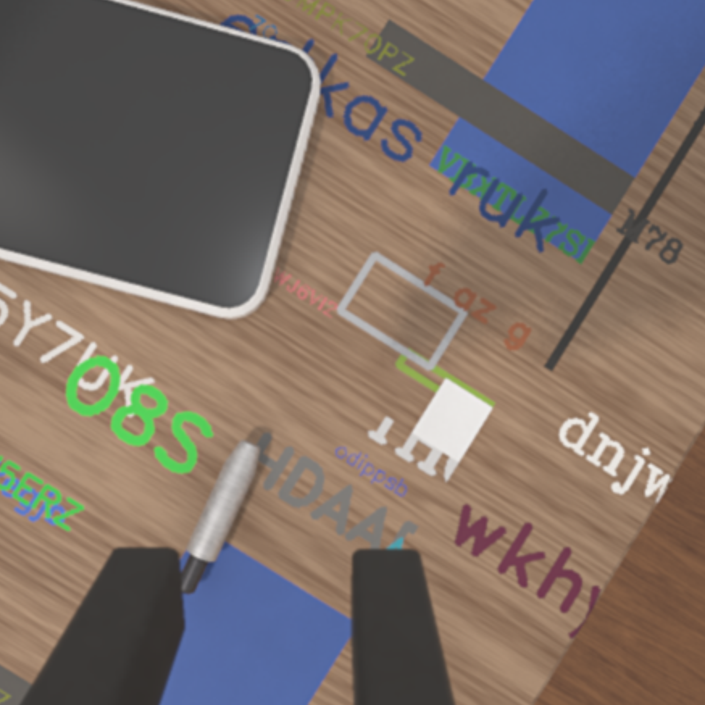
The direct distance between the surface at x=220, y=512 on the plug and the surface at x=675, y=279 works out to 14 cm.
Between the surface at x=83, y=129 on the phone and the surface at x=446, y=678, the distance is 16 cm.
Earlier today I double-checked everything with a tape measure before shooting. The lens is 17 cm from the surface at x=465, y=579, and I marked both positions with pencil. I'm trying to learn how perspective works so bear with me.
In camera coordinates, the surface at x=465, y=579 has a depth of 17 cm.
